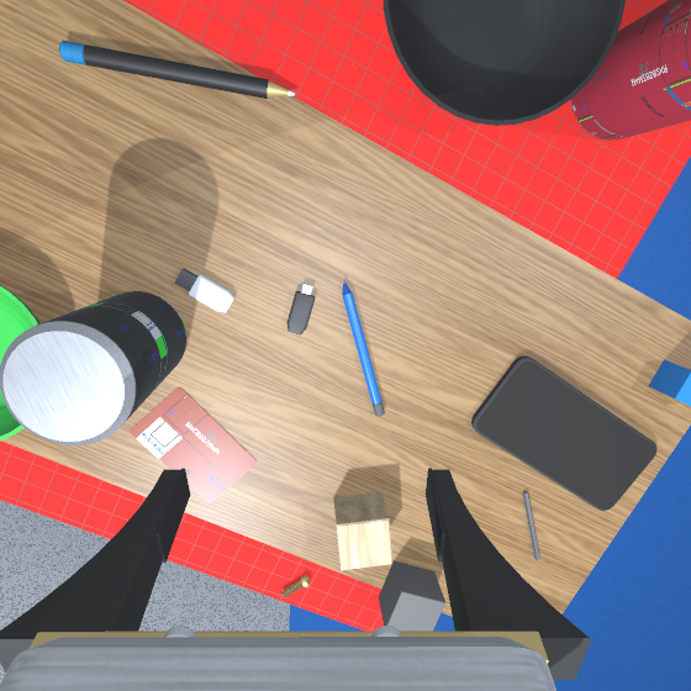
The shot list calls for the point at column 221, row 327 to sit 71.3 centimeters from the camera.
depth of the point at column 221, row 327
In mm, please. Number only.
371

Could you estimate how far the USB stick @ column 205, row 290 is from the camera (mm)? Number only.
356

